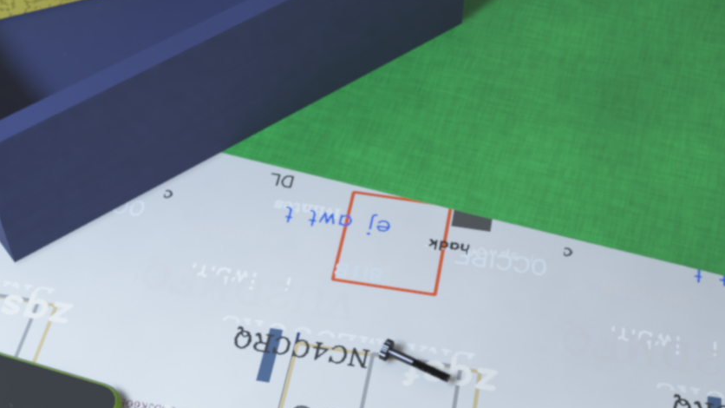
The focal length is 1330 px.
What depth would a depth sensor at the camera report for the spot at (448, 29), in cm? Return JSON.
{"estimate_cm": 69.3}
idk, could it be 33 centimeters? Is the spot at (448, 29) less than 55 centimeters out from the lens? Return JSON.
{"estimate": false}
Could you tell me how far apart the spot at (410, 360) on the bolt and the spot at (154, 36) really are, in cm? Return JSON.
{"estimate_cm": 23.4}
